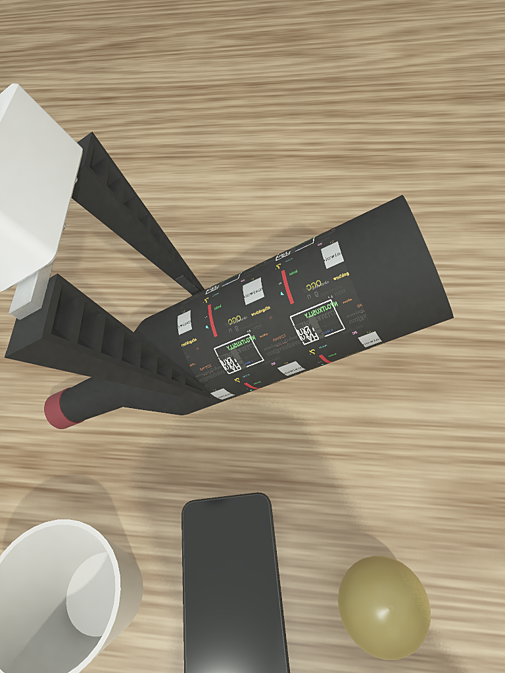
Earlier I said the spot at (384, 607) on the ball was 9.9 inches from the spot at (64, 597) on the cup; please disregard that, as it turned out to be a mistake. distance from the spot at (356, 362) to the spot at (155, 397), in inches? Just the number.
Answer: 7.4
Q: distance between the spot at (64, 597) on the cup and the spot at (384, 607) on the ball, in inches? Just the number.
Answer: 8.9
